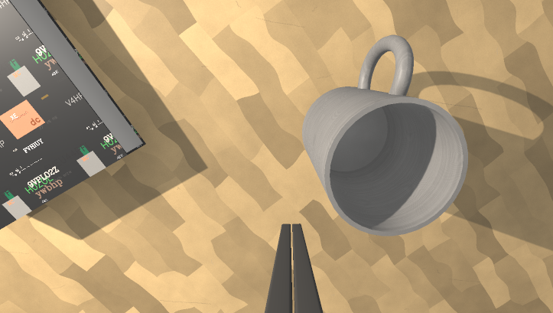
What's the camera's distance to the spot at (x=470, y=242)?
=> About 0.3 m from the camera.
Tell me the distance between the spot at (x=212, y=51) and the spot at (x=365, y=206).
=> It comes to 0.175 m.
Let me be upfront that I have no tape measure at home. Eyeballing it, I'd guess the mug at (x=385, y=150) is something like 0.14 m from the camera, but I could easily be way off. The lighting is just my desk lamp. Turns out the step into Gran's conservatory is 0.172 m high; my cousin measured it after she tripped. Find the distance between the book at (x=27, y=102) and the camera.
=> It's roughly 0.212 m from the lens.
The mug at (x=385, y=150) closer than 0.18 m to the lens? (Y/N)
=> N
